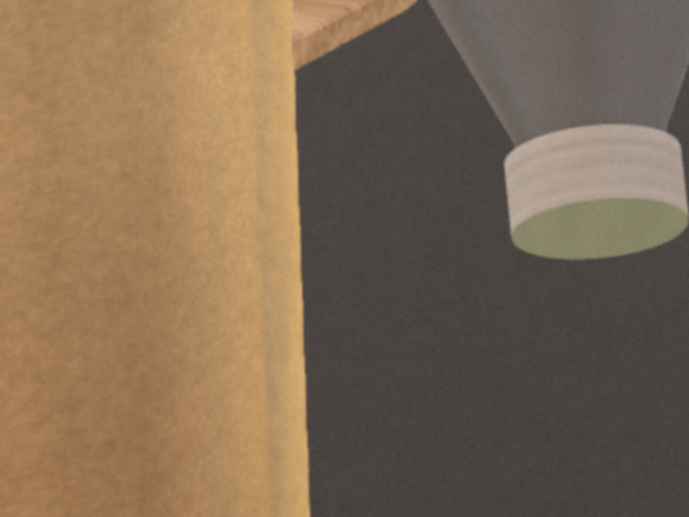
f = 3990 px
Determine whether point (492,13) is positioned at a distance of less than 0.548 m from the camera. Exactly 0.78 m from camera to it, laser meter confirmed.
Nope.
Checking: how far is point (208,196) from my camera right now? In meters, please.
0.434 m.
